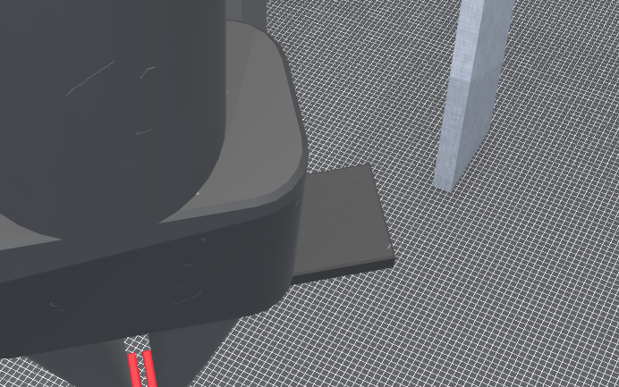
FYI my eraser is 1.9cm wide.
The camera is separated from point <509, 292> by 182.1cm.
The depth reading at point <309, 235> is 25.9cm.
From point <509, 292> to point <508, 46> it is 58.1cm.
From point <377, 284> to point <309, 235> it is 157.2cm.
